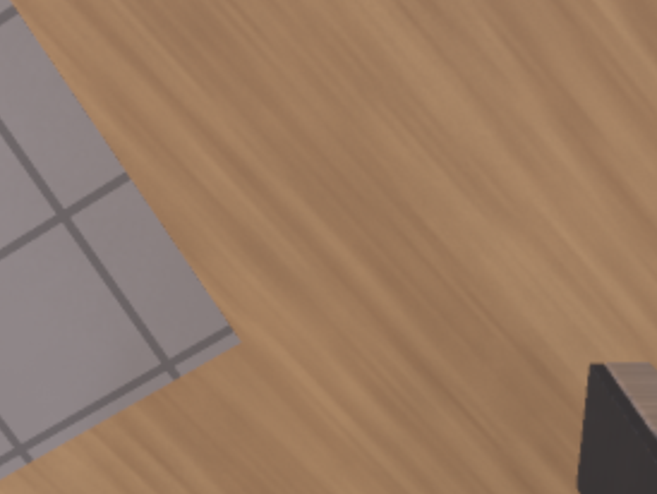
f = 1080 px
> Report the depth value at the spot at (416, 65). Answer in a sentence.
The z-distance from the camera to the spot at (416, 65) is 26.5 cm.
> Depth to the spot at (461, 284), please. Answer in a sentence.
Seen from the camera, the spot at (461, 284) lies at a depth of 28.3 cm.
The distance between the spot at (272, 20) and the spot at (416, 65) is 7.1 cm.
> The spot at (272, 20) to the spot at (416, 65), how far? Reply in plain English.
Straight-line distance, the spot at (272, 20) to the spot at (416, 65): 7.1 cm.
